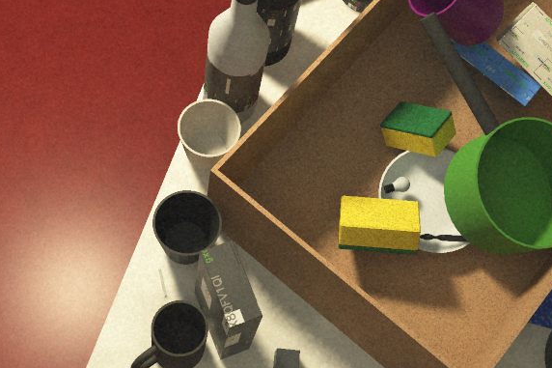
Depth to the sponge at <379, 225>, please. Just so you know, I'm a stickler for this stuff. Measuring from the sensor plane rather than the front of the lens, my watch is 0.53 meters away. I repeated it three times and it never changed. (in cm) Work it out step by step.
Real size ≈ 10.1 cm
Endpoints: (340, 222), (420, 228)
Size in the image = √((420 − 340)² + (228 − 222)²) = 80 px
Focal length ≈ 990 px
Depth = focal length × real size ÷ size in the image = 990 × 10.1 ÷ 80 = 125.0 cm
